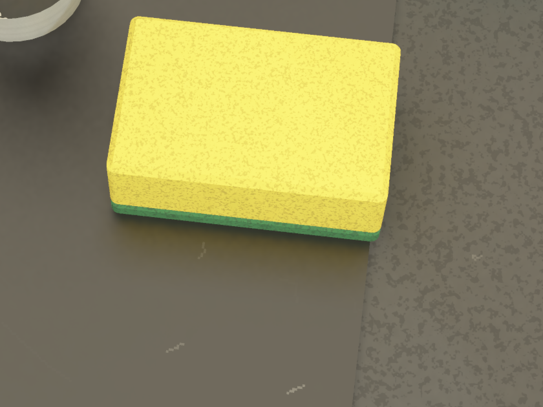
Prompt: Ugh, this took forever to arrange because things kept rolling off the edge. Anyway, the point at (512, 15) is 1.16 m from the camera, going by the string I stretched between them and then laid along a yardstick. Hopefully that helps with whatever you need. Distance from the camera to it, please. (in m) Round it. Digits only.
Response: 1.16

